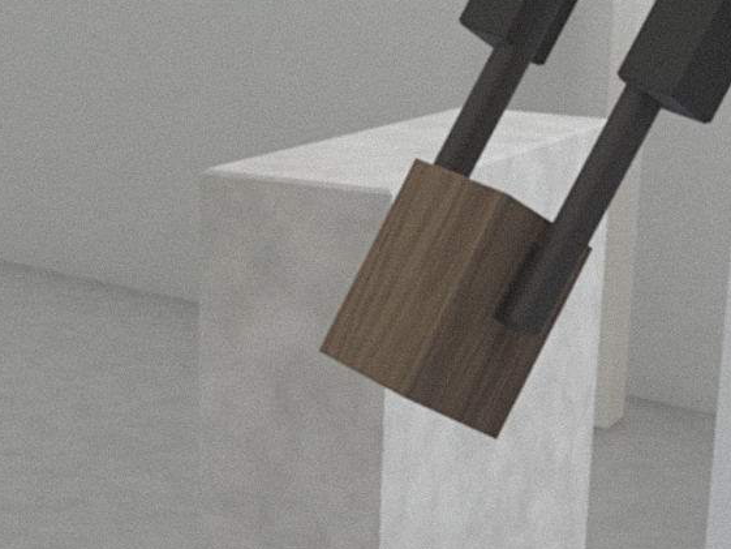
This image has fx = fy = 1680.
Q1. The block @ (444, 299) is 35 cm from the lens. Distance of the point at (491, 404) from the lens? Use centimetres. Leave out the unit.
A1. 36.8

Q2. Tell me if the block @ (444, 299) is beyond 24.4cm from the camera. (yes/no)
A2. yes

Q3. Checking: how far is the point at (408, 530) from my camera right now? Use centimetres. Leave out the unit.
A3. 126.6

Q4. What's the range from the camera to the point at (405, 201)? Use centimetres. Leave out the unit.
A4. 36.6

